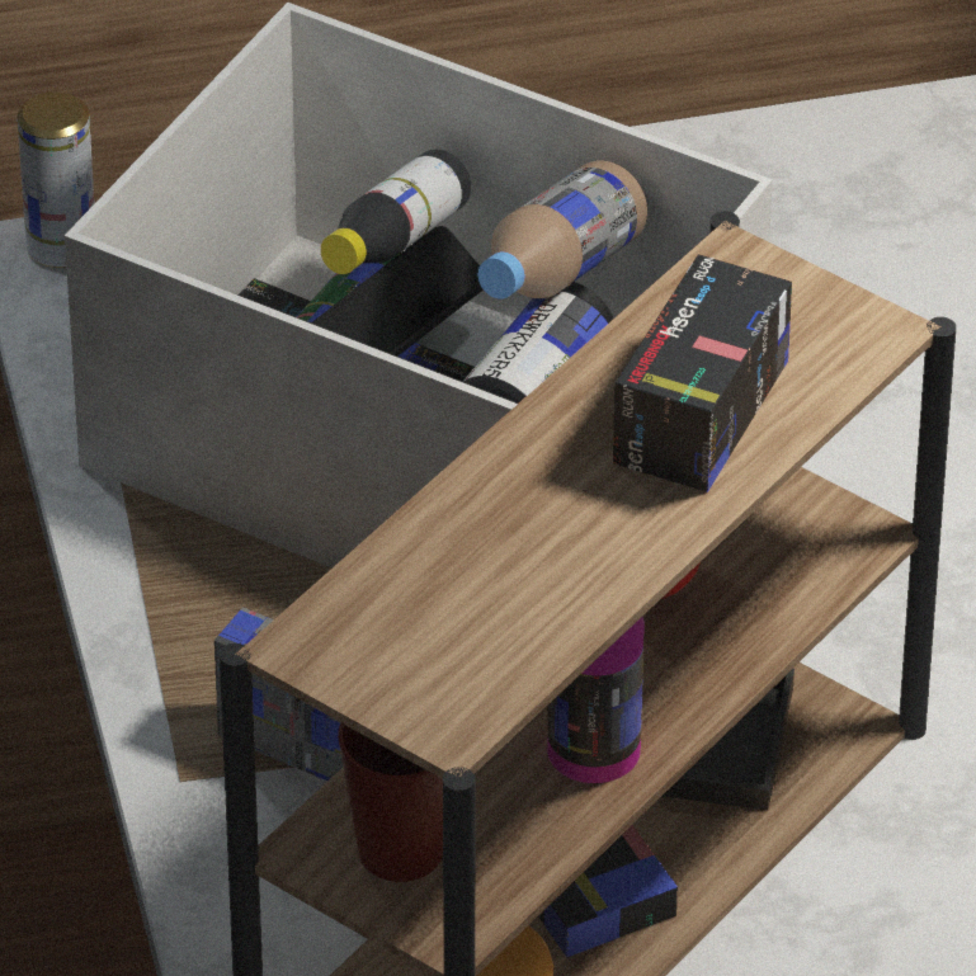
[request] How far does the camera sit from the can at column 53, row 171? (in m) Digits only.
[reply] 4.35
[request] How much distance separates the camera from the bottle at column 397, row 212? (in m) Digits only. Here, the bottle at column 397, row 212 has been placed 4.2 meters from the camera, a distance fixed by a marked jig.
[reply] 4.2
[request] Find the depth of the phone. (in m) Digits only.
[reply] 4.24
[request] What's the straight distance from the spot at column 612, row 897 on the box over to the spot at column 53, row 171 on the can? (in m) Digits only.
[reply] 0.79
